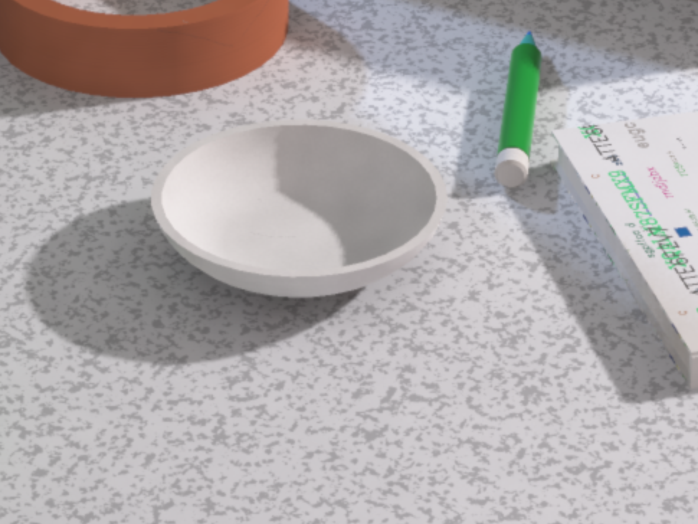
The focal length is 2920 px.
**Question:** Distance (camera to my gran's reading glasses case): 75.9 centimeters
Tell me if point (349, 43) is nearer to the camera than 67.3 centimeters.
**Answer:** No.

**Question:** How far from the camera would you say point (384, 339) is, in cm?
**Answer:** 78.6 centimeters.

